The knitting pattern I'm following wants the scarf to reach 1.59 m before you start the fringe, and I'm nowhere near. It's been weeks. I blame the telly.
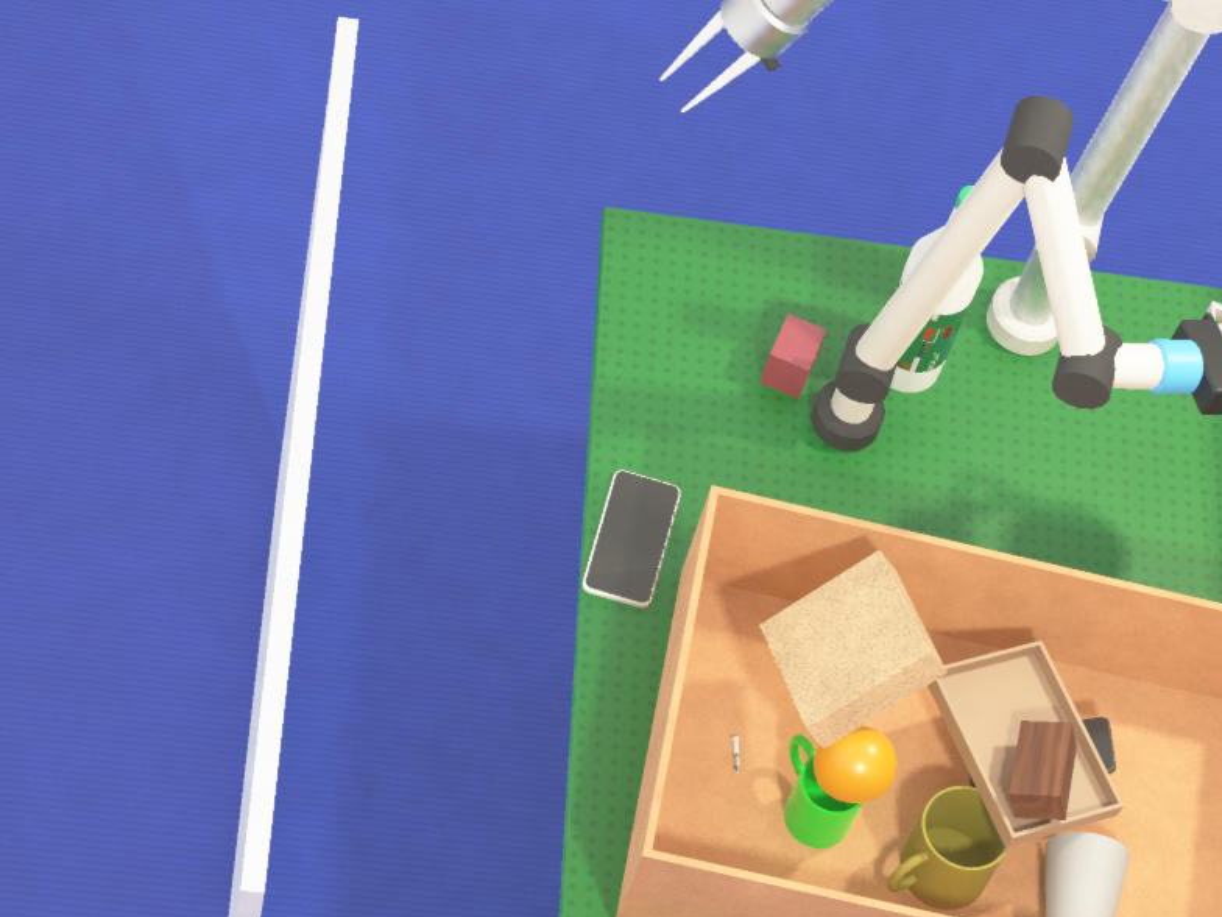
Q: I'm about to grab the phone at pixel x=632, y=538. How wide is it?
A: 0.07 m
